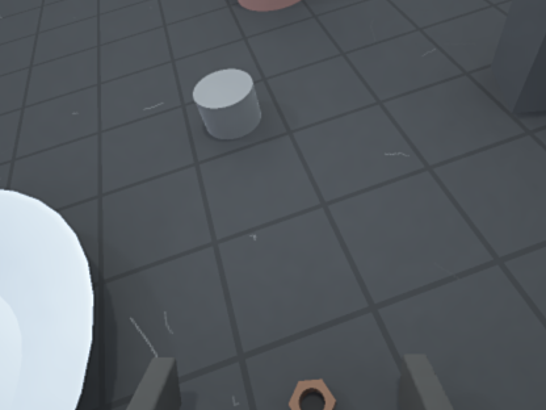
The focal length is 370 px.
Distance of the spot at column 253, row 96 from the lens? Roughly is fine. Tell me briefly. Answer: Roughly 20cm.
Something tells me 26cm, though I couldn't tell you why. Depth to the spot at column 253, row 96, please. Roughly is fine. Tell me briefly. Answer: Maybe 20cm.
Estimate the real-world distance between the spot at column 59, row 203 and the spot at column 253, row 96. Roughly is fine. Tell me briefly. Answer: 11cm
